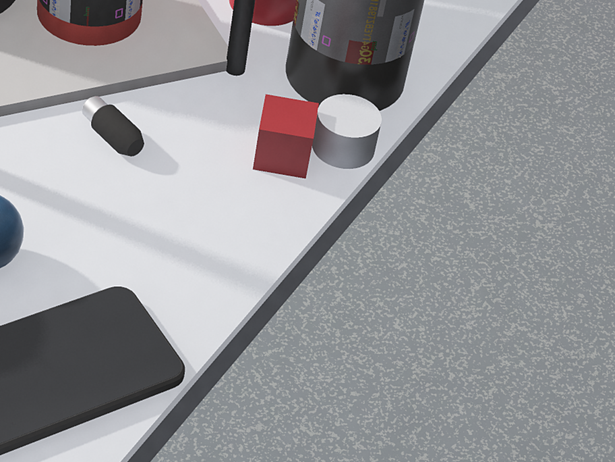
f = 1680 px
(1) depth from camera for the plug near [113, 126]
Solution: Approx. 97 cm.
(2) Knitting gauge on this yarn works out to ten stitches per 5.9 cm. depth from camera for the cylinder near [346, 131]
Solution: Approx. 98.3 cm.
